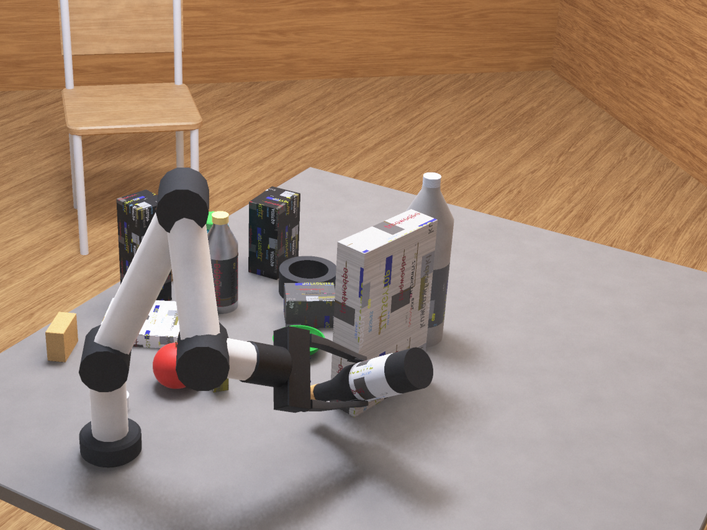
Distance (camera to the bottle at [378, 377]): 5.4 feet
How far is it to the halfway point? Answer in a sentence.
That comes to 2.7 feet.
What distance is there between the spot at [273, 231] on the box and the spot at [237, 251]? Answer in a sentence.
It comes to 0.4 feet.
